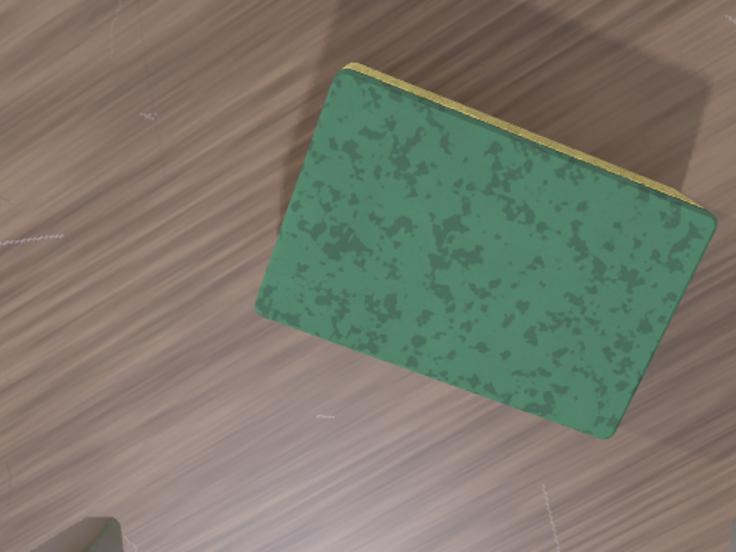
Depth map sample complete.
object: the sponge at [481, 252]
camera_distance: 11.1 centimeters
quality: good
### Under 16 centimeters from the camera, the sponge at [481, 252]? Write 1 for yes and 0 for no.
1

